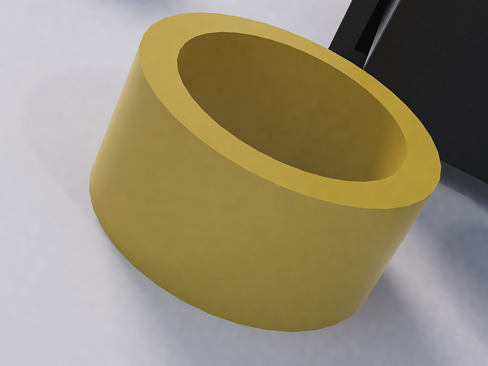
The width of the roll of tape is 93 mm.
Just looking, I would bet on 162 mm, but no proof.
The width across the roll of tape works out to 93 mm.
